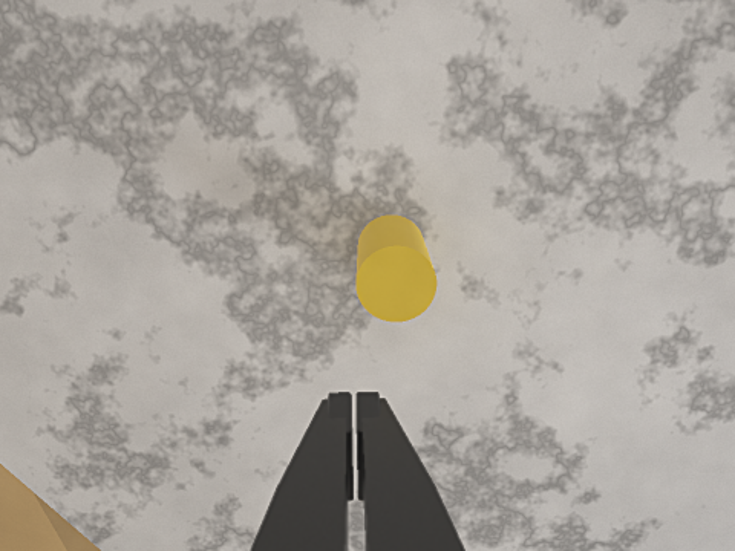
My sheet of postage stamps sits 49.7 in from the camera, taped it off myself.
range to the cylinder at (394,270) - 9 in
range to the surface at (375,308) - 9.2 in
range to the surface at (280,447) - 12.4 in
